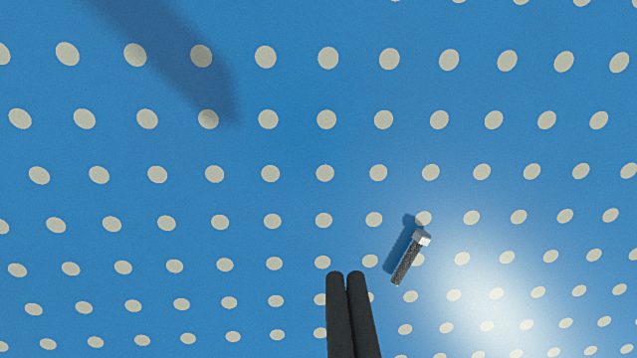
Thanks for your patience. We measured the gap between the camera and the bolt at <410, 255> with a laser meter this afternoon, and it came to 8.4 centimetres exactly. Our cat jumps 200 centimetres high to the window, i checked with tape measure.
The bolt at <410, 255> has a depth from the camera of 8.4 centimetres.
